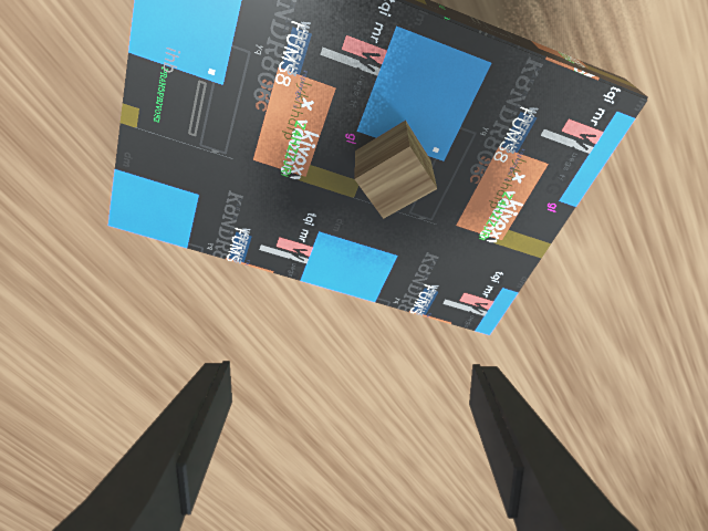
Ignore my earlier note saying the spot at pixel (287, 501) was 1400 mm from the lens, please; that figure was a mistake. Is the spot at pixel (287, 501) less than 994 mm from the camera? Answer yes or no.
yes
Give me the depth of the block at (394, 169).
233 mm
